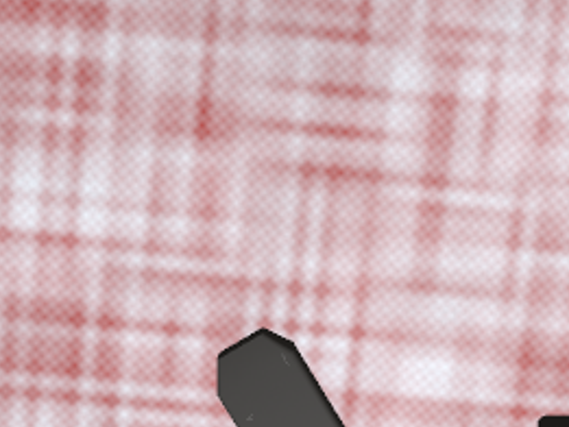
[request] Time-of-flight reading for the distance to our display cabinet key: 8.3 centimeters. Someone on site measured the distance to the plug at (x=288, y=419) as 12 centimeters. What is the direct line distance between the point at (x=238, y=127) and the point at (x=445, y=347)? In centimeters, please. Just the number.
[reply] 4.7
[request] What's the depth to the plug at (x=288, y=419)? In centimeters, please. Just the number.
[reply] 12
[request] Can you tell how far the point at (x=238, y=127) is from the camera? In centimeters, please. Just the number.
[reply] 12
